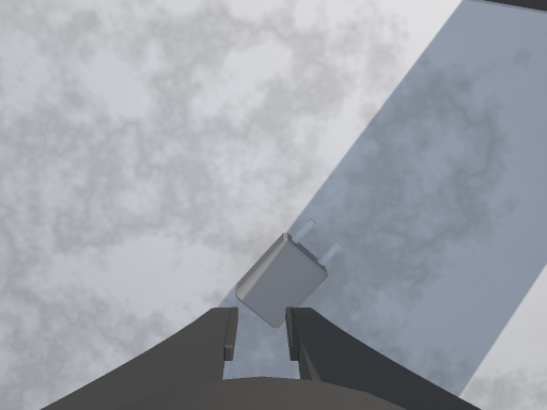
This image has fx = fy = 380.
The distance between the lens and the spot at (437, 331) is 22 centimetres.
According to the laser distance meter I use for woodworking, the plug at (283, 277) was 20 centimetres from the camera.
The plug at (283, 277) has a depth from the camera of 20 centimetres.
